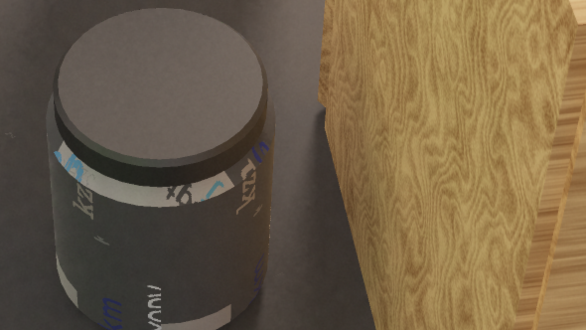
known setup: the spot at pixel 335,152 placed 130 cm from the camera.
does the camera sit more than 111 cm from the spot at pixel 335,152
Yes.

